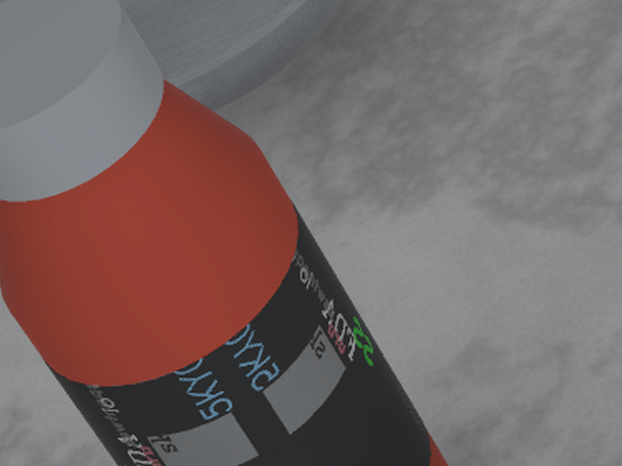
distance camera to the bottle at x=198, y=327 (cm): 38.1
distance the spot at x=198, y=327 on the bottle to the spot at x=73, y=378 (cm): 2.2
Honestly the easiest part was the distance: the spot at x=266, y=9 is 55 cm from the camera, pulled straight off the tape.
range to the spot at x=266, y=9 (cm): 55
